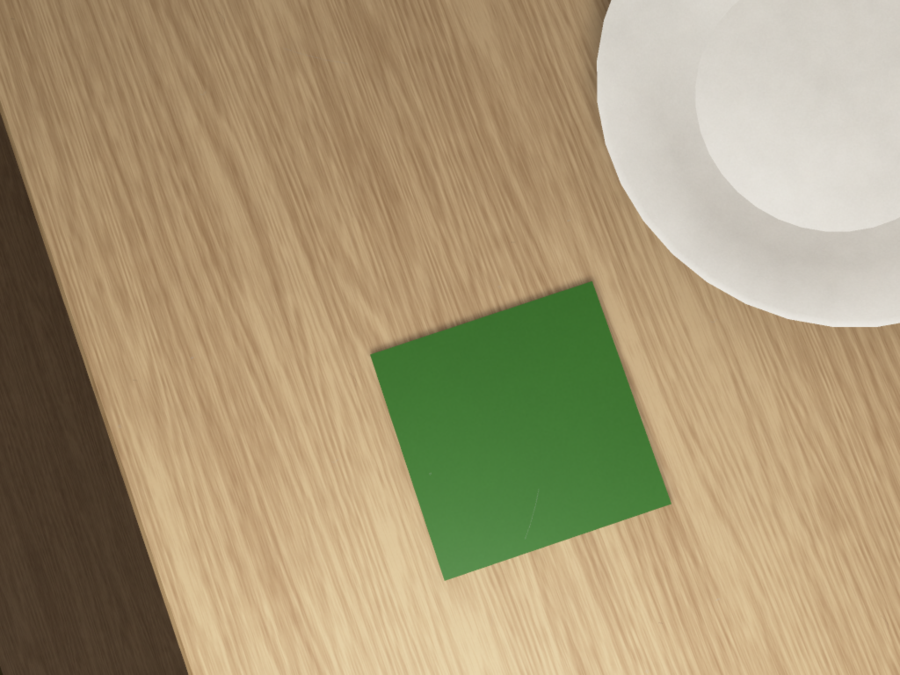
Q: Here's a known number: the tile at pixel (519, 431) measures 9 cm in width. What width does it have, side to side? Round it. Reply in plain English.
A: 9 cm wide.
